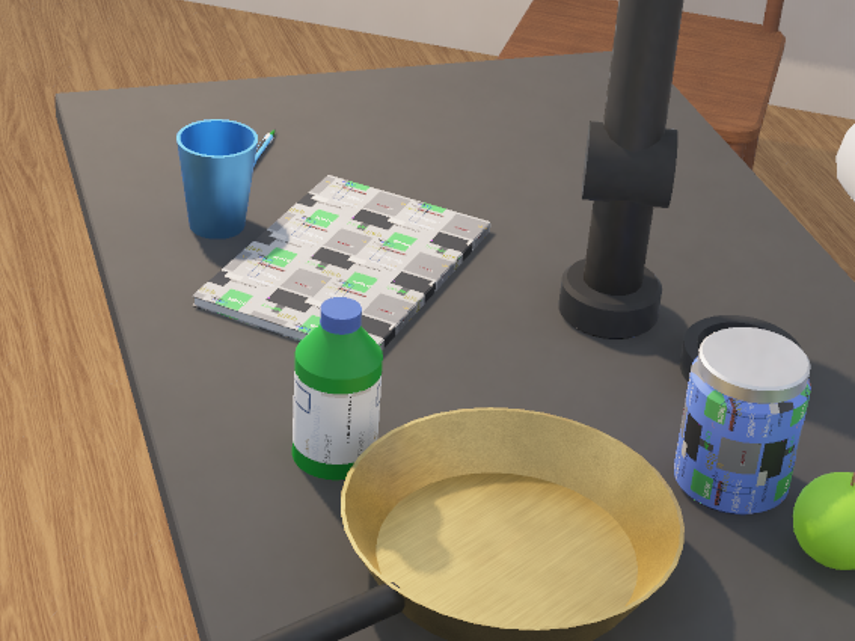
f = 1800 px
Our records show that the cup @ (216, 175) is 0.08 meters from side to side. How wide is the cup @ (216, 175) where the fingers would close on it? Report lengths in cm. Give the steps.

Actual size ≈ 8.0 cm (your figure)
Answer: 8.0 cm
